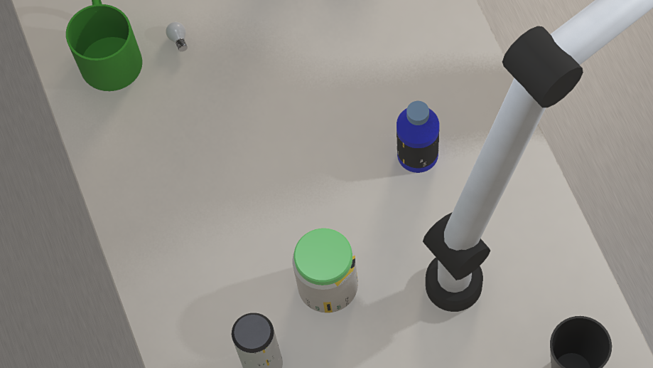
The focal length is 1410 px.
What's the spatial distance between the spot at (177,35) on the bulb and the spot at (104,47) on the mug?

0.11m

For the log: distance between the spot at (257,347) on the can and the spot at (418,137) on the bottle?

0.37m

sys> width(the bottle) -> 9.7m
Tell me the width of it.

Roughly 0.06m. The 9.7m figure must have the wrong number or unit.

